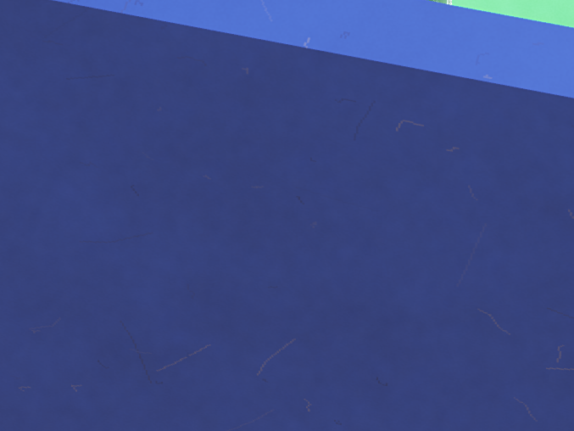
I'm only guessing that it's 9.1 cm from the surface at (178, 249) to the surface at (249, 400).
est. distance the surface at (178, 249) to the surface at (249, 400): 7.1 cm.
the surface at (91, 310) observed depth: 106.7 cm.
